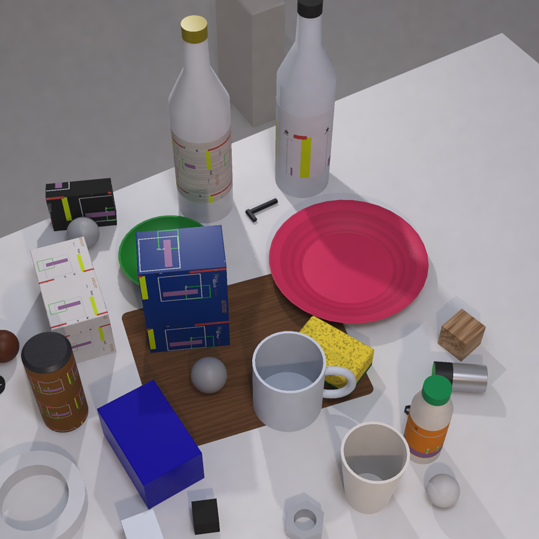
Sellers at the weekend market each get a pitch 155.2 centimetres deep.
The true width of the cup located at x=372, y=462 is 6.6 centimetres.
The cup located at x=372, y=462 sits 104.5 centimetres from the camera.
